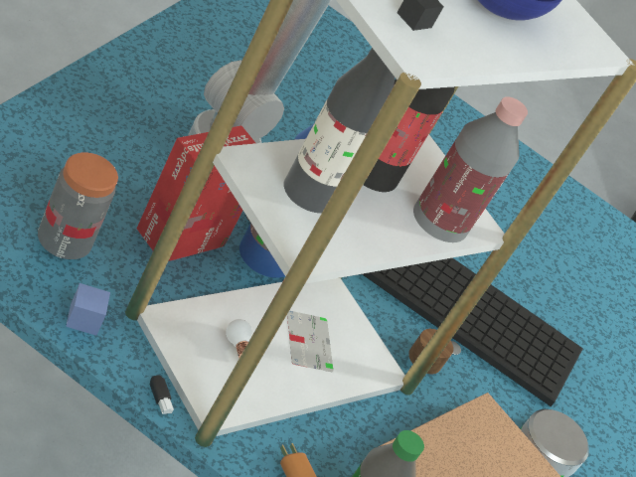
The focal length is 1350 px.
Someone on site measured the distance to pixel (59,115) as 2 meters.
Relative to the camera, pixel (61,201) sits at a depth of 1.7 meters.
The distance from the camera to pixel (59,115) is 2 meters.
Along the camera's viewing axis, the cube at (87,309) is 1.7 meters out.
